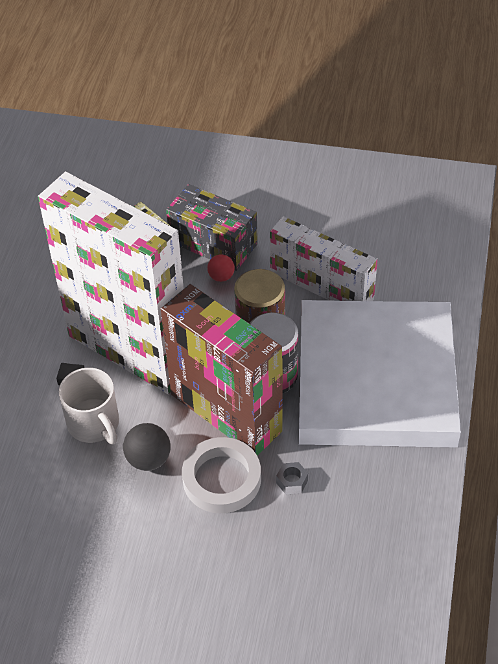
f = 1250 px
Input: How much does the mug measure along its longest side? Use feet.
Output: 0.4 feet
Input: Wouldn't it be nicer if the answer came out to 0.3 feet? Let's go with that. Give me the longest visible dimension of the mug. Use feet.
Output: 0.4 feet
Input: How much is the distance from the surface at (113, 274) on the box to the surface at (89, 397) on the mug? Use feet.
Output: 0.7 feet
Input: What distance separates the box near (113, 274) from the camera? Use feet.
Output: 5.6 feet
